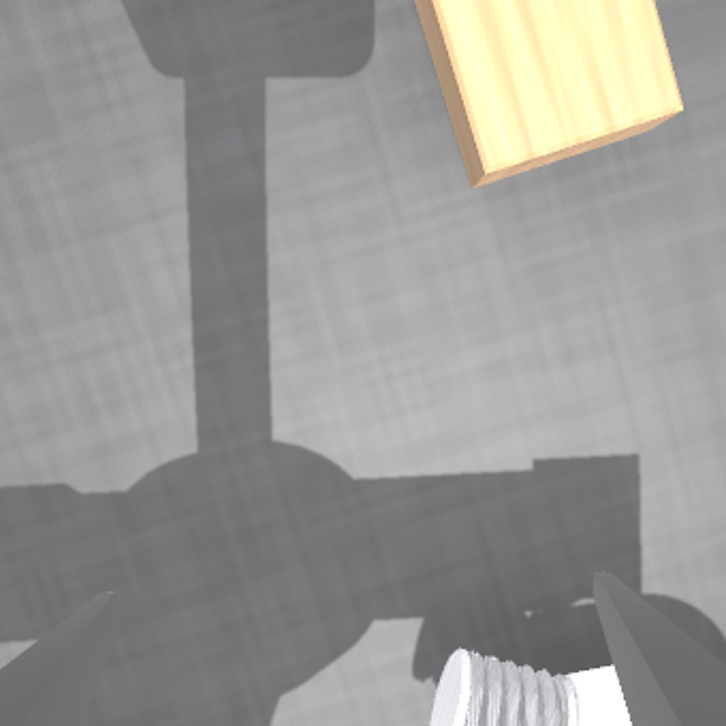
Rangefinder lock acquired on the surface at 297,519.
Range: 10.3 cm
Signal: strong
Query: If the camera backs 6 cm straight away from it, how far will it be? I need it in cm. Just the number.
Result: 16.3
